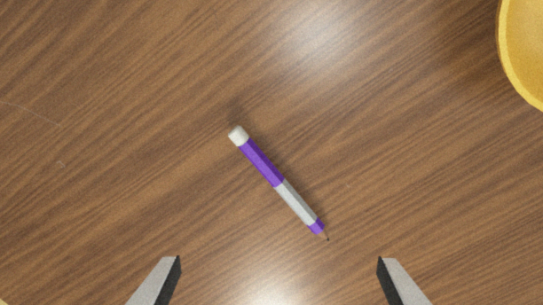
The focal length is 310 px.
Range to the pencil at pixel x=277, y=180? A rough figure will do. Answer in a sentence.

The pencil at pixel x=277, y=180 has a depth from the camera of 7 inches.

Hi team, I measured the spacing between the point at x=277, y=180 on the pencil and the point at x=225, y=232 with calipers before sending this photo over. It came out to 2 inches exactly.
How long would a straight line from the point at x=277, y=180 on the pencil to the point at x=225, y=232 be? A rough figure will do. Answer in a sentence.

The 3D distance between the point at x=277, y=180 on the pencil and the point at x=225, y=232 comes to 2 inches.

